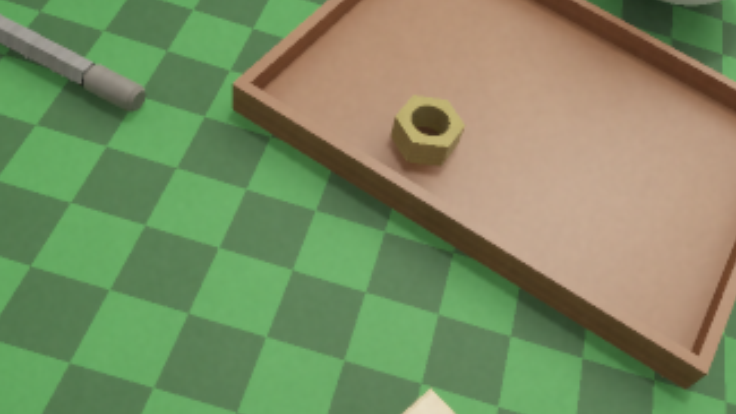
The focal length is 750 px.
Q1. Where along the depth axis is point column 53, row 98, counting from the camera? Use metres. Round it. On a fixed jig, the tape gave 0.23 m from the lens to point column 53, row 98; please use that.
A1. 0.23

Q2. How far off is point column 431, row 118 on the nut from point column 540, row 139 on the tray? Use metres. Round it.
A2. 0.04

